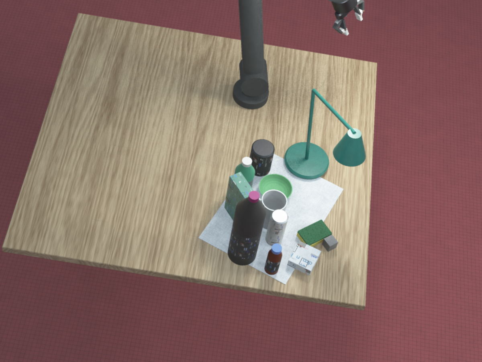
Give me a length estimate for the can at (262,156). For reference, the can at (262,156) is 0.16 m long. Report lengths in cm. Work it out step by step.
True size = 16.0 cm (given)
So the length is 16.0 cm.
